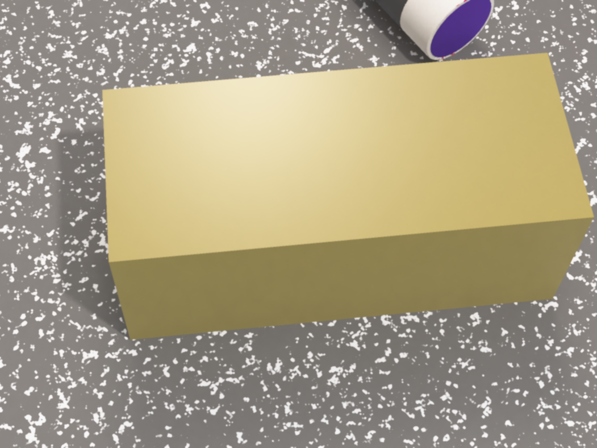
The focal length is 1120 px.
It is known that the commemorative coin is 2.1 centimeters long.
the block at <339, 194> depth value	27.2 centimeters
